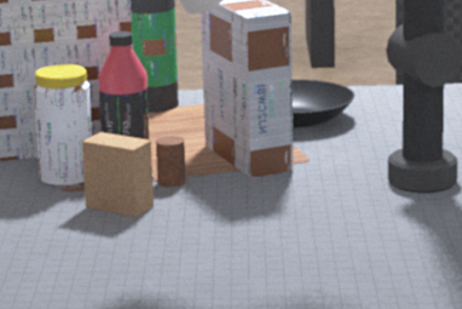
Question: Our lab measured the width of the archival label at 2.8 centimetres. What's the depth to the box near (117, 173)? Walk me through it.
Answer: Actual size ≈ 8.5 cm
Opposite edges: (83, 176), (151, 173)
Size in pixels = √((151 − 83)² + (176 − 173)²) = 68 px
Focal length ≈ 1500 px
Depth = focal length × actual size / size in pixels = 1500 × 8.5 / 68 = 187.5 cm
